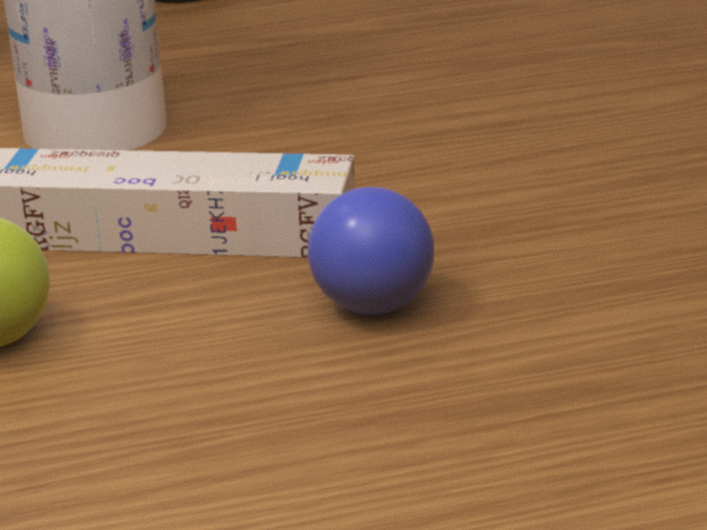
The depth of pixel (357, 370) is 72.7 centimeters.
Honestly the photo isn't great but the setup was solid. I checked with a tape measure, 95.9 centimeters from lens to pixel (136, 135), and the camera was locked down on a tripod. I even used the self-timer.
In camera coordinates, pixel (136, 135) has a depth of 95.9 centimeters.
